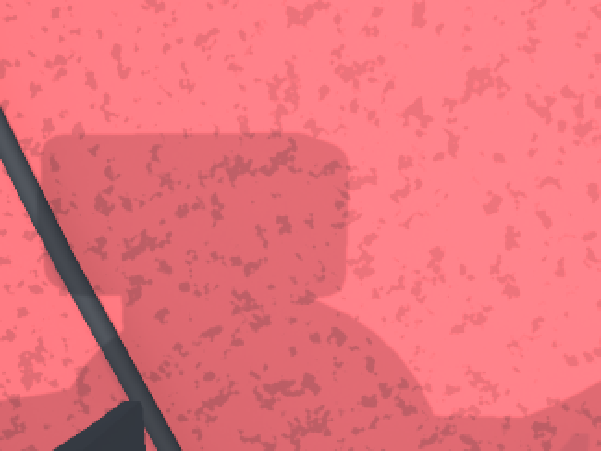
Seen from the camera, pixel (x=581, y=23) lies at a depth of 0.12 m.
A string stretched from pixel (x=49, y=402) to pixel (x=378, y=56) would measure 0.11 m.
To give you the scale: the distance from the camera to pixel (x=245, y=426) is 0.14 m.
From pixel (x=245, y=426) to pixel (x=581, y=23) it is 0.12 m.
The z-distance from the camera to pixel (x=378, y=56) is 0.13 m.
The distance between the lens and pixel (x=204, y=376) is 0.14 m.
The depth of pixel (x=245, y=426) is 0.14 m.
